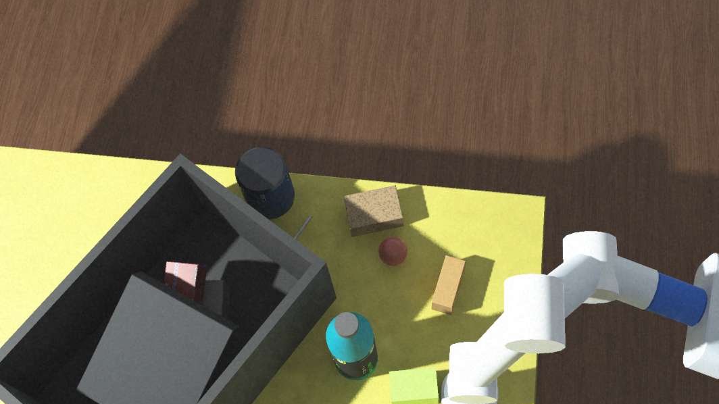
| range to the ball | 1.48 m |
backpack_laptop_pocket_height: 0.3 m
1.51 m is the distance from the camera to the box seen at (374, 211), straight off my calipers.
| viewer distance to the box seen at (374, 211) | 1.51 m |
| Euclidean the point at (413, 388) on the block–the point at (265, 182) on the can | 0.35 m |
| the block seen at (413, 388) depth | 1.39 m |
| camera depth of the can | 1.46 m |
